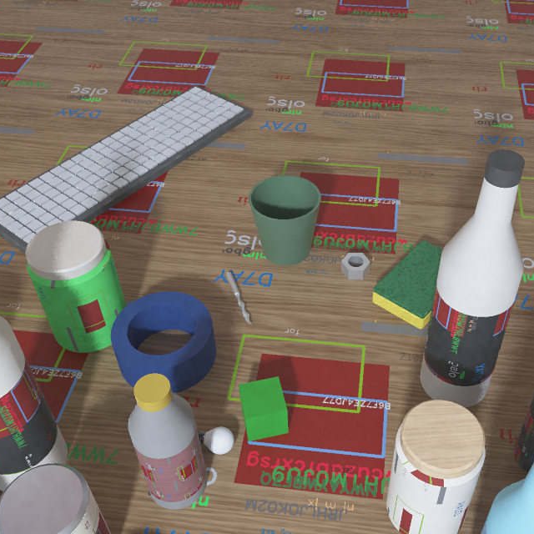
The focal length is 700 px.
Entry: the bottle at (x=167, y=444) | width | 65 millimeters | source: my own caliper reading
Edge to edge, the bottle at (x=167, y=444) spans 65 millimeters.
